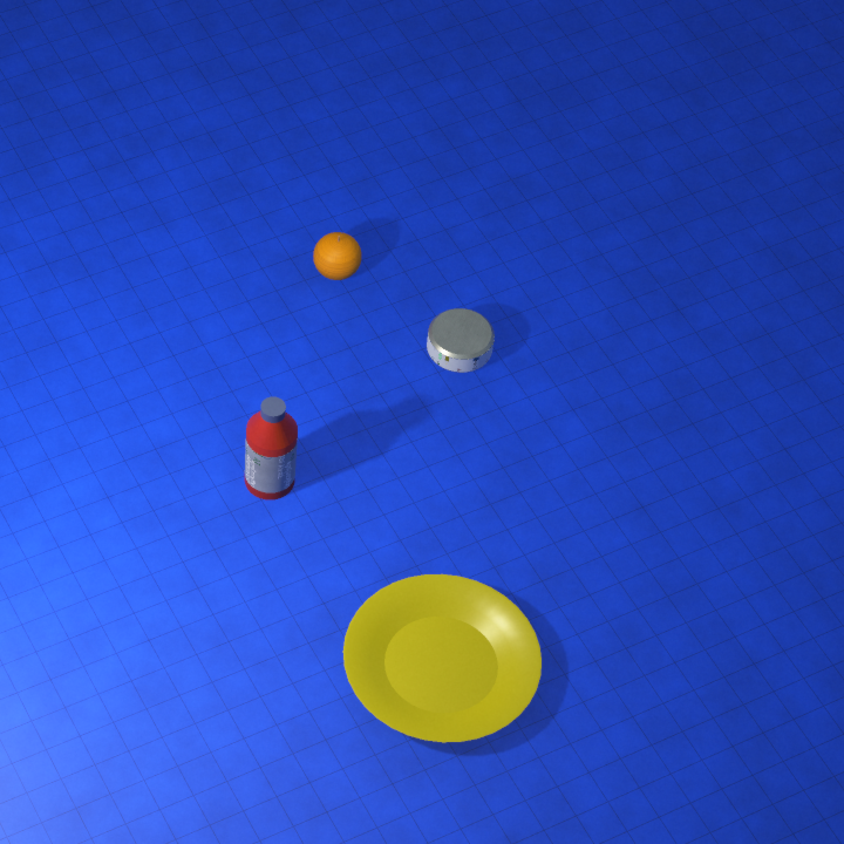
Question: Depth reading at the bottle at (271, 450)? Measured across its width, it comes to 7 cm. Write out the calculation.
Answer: Physical size ≈ 7.0 cm, as given
Edge pixels: (245, 446), (295, 449)
Apparent size = √((295 − 245)² + (449 − 446)²) = 50 px
Focal length ≈ 2610 px
Distance from the camera = focal length × physical size ÷ apparent size = 2610 × 7.0 ÷ 50 = 365.4 cm
